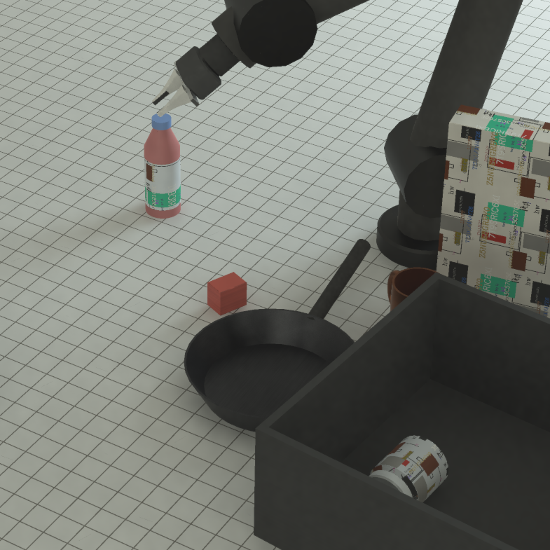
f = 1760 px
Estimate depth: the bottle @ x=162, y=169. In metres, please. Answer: 2.7
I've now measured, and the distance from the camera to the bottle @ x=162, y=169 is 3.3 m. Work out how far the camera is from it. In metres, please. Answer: 3.3
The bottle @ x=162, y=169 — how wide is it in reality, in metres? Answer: 0.07
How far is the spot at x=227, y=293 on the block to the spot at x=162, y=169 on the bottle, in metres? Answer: 0.33
